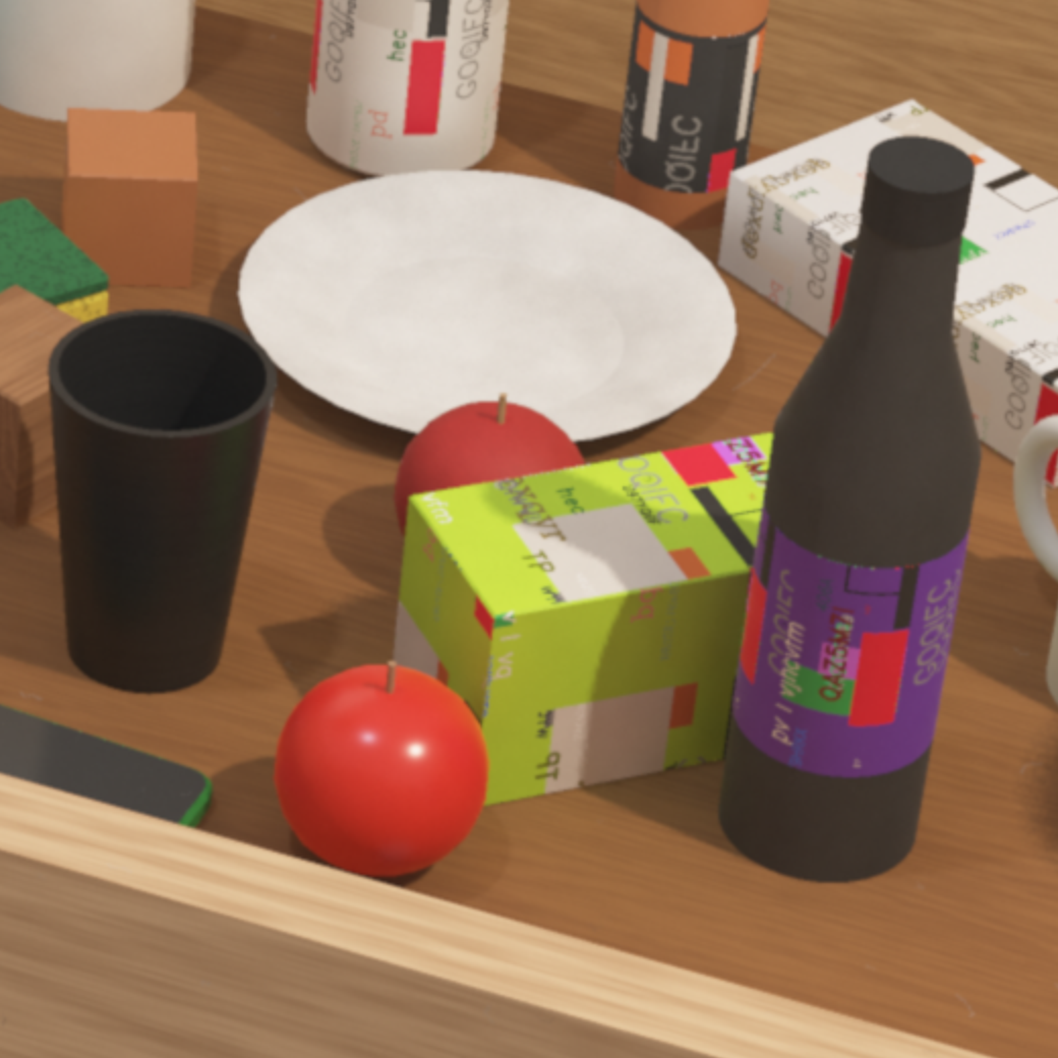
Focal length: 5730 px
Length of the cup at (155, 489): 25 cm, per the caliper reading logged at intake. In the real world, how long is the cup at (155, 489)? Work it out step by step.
Actual span = 25.0 cm (your figure)
Answer: 25.0 cm
